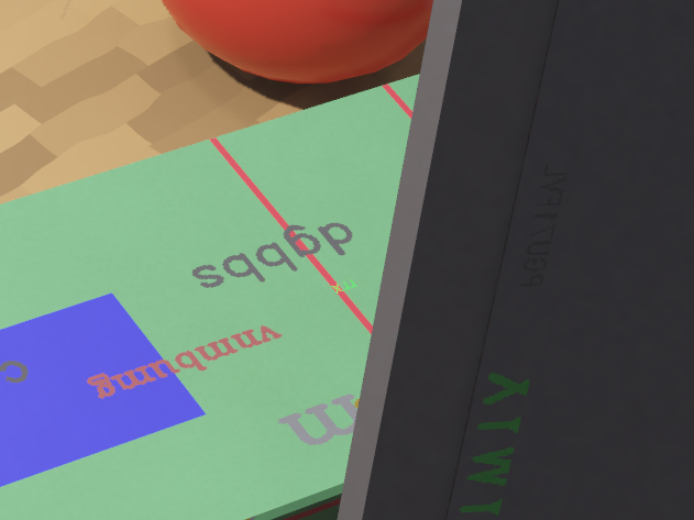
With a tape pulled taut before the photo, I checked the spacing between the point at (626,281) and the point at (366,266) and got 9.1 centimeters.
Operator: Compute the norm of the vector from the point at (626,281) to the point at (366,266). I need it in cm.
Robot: It's 9.1 centimeters, as stated.
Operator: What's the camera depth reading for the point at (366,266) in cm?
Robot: Depth: 34.1 centimeters.
